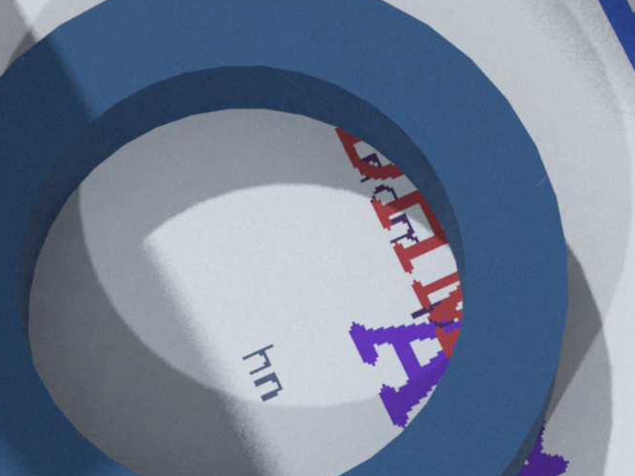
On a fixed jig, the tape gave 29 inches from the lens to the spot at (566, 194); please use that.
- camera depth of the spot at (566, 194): 29 inches
